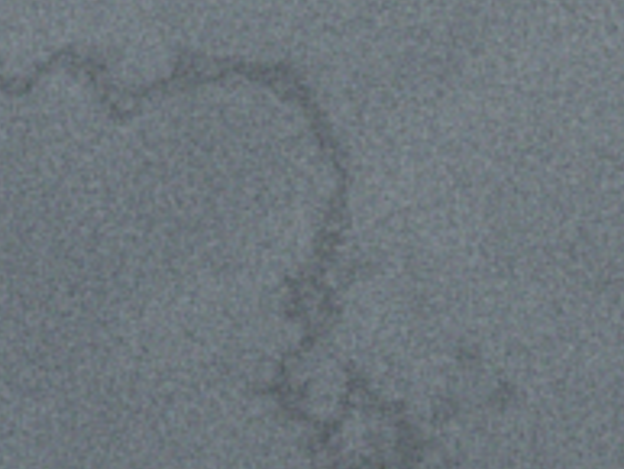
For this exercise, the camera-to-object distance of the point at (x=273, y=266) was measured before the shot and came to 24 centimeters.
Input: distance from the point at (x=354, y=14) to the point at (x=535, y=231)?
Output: 5.4 centimeters
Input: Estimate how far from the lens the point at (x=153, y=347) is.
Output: 24.2 centimeters
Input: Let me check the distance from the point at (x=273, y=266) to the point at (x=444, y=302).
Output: 3.3 centimeters
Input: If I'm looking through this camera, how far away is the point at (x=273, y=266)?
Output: 24 centimeters
